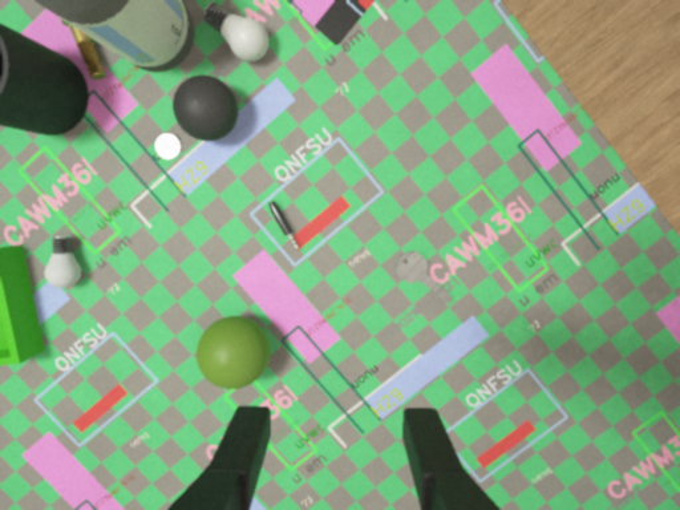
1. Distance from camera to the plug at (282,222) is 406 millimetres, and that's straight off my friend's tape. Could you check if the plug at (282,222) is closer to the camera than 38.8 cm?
no
